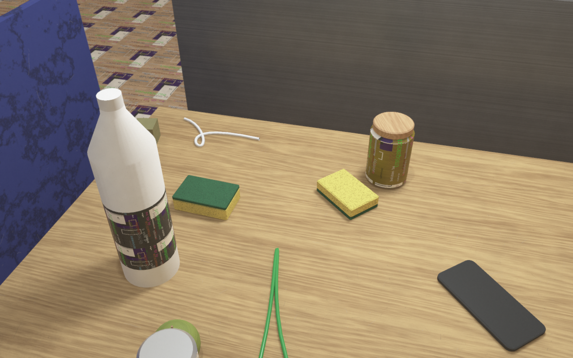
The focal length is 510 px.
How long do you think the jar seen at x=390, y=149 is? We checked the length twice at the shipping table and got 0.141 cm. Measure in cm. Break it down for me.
0.141 cm can't be right, so I'll go by the picture.
Distance from the camera ≈ 94.4 cm
Edge pixels: (385, 188), (394, 112)
Size in pixels = √((394 − 385)² + (188 − 112)²) = 77 px
Real size = distance from the camera × size in pixels ÷ focal length = 94.4 × 77 ÷ 510 = 14.3 cm
